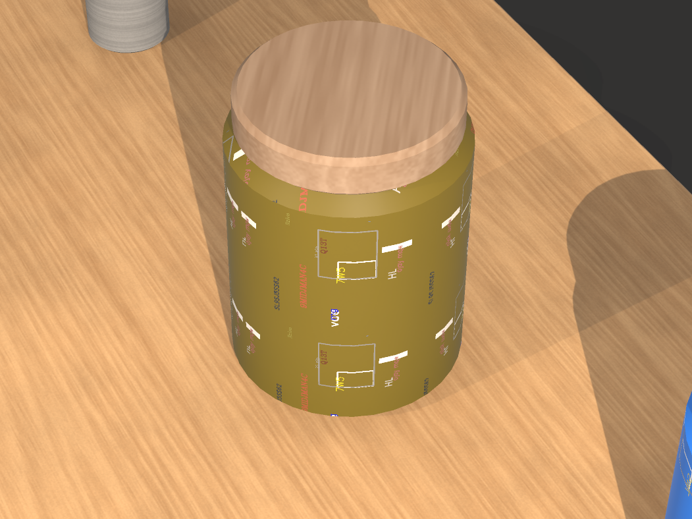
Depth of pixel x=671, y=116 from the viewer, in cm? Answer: Maybe 117.6 cm.
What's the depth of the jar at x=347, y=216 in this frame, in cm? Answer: That's 58.7 cm.
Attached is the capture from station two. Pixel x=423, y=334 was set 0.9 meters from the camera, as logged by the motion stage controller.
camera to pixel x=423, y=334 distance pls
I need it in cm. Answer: Using the given value, 90 cm.
